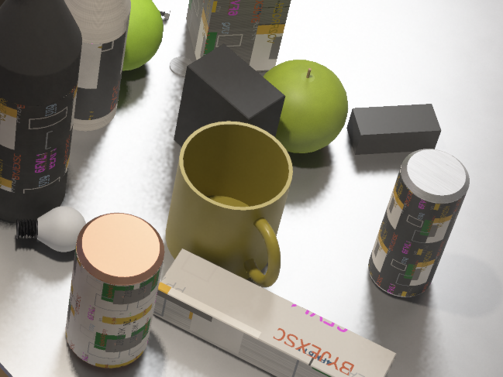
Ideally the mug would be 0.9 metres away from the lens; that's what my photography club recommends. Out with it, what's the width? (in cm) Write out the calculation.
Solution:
Depth ≈ 136.1 cm
Opposite edges: (173, 189), (283, 210)
Apparent size = √((283 − 173)² + (210 − 189)²) = 112 px
Focal length ≈ 1720 px
Physical size = depth × apparent size ÷ focal length = 136.1 × 112 ÷ 1720 = 8.9 cm
